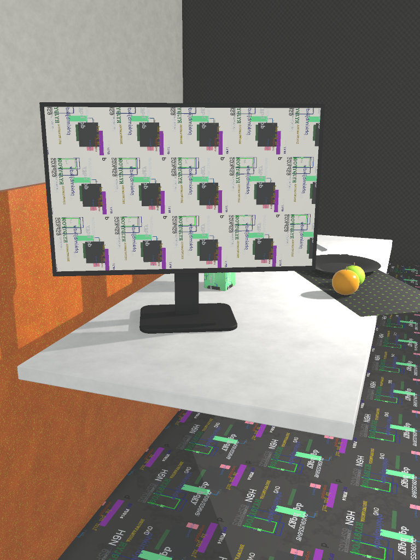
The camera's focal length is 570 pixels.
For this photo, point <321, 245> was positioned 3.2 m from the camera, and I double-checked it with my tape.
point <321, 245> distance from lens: 3.2 m
